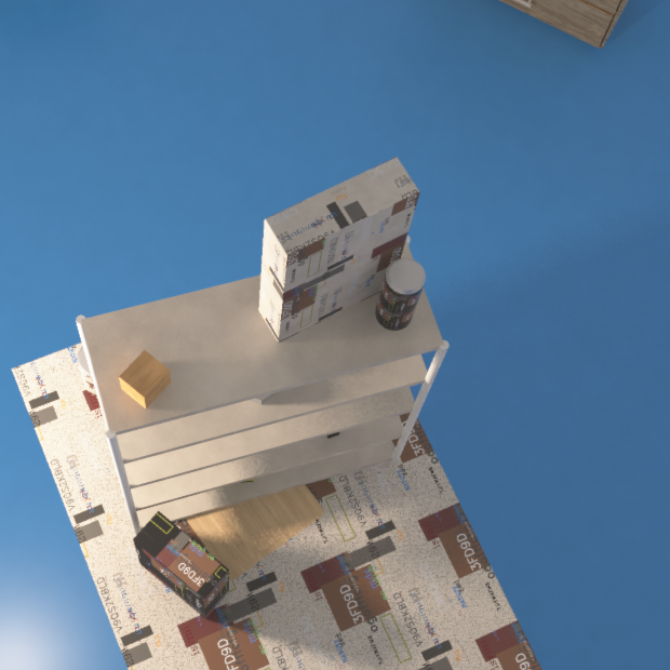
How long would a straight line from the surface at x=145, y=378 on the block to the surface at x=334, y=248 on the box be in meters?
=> 0.32 m
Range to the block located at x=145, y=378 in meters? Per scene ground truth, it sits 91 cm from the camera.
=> 0.91 m
